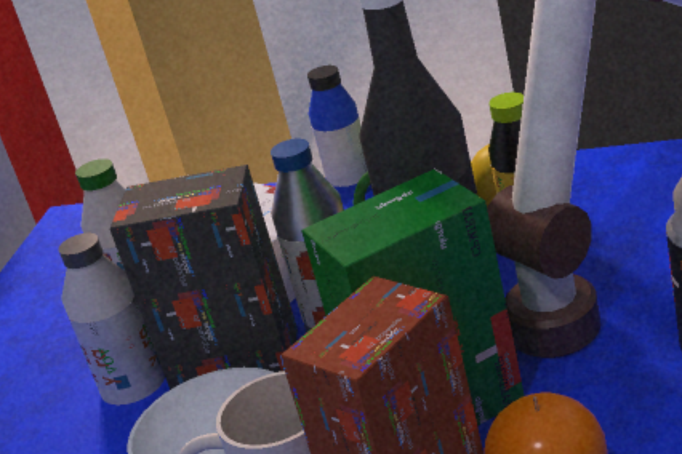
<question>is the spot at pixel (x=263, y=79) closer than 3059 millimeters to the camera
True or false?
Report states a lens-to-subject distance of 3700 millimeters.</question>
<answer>false</answer>
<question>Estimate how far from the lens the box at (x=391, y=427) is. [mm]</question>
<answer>959 millimeters</answer>
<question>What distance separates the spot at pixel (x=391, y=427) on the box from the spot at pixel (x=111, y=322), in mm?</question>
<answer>444 millimeters</answer>
